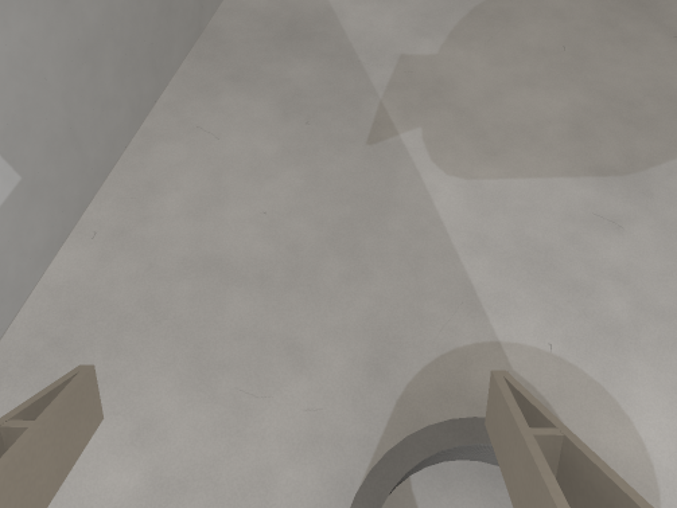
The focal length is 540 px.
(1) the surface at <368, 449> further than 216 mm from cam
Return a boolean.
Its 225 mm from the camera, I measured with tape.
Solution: True
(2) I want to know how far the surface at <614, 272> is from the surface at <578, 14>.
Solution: Roughly 227 mm
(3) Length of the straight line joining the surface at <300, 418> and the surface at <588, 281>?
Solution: Roughly 160 mm
